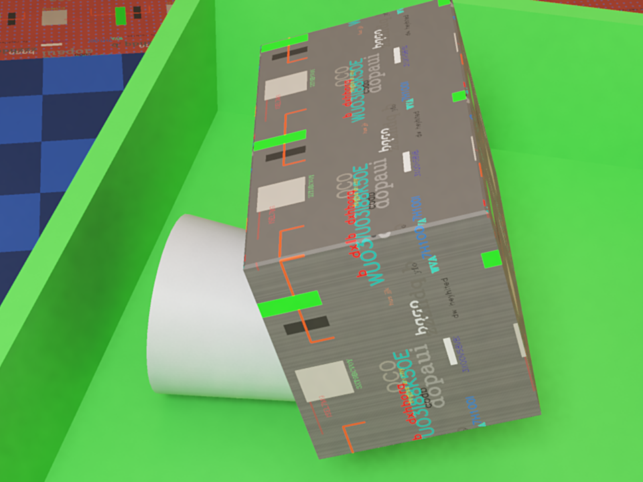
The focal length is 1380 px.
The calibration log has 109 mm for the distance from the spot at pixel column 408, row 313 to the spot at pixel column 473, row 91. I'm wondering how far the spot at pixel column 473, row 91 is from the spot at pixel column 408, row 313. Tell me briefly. No need to estimate: it's 109 mm.
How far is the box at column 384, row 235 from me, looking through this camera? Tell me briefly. That's 365 mm.
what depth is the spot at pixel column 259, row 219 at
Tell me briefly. That's 387 mm.
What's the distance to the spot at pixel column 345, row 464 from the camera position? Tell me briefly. Depth: 477 mm.
